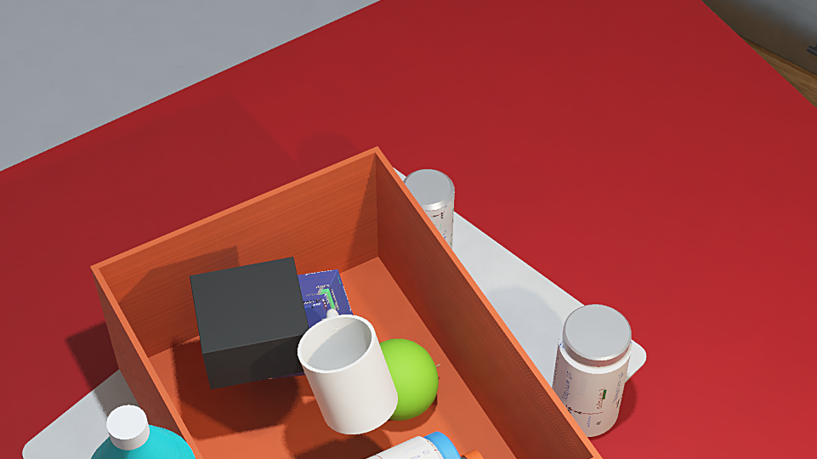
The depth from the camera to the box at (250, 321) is 1.4m.
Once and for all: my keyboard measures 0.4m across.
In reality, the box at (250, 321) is 0.1m wide.
